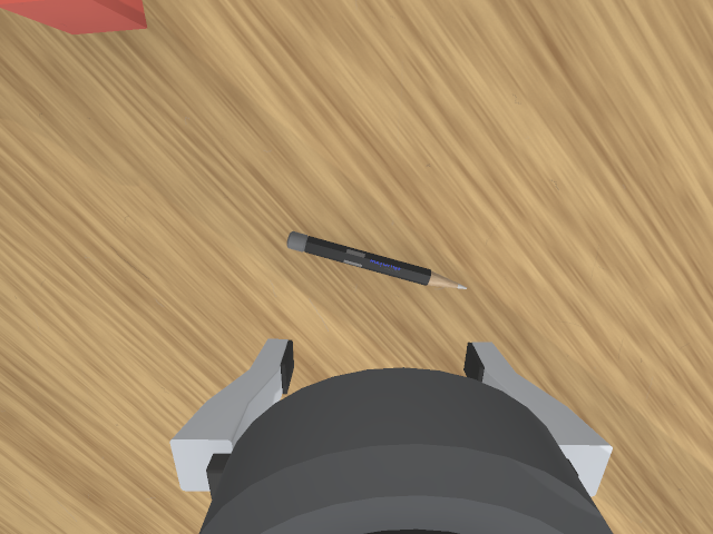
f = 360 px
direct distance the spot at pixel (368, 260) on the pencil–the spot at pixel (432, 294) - 4.2 centimeters
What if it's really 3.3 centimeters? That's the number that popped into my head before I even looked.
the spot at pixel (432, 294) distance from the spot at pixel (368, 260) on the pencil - 4.2 centimeters
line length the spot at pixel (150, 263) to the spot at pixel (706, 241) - 29.4 centimeters
